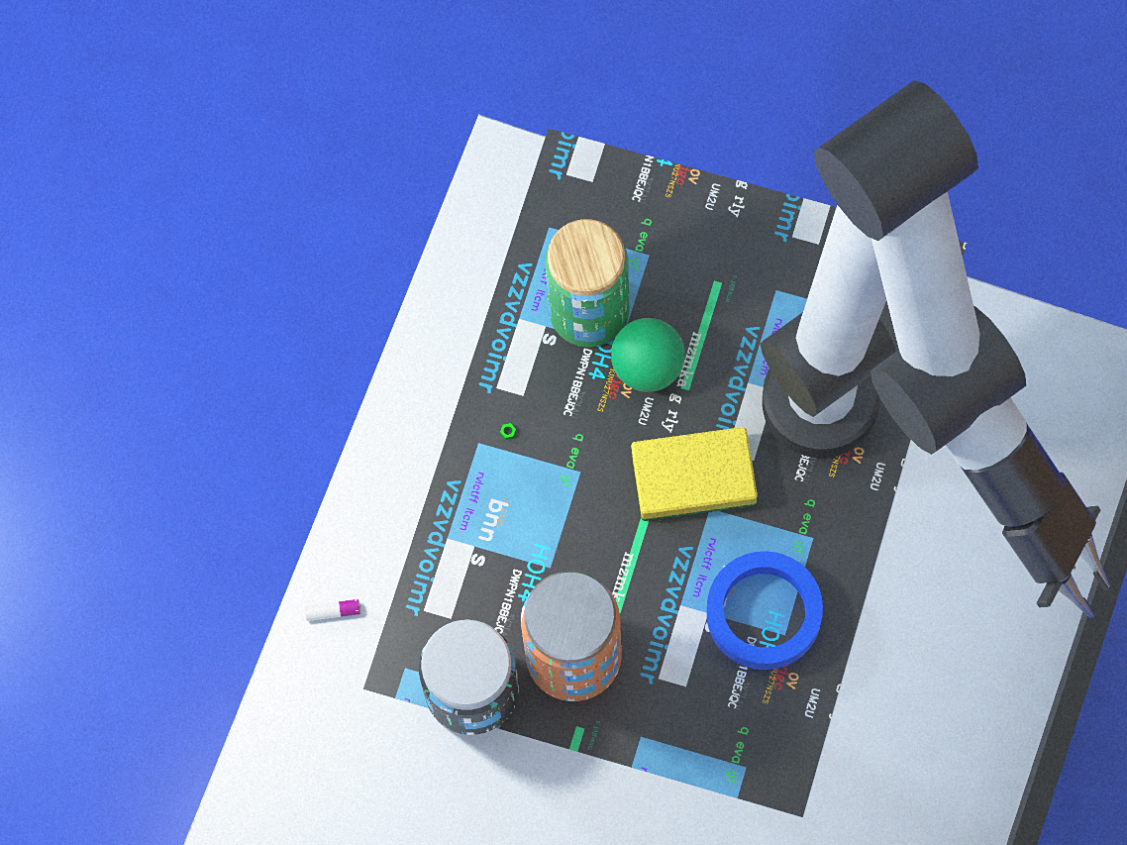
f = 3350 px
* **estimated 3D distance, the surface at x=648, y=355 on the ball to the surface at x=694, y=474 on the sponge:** 0.12 m
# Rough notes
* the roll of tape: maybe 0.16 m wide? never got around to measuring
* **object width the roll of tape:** 0.1 m
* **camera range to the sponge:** 3.09 m
